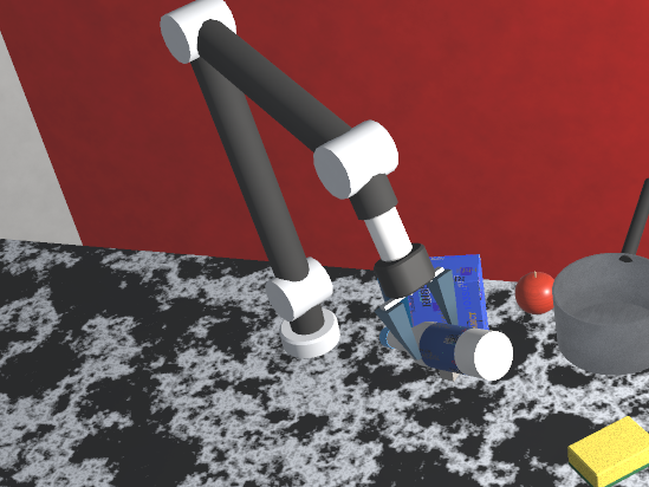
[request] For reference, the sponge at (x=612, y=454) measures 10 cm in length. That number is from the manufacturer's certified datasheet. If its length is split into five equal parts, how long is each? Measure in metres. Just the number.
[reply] 0.02
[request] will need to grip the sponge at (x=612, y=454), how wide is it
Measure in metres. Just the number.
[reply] 0.07
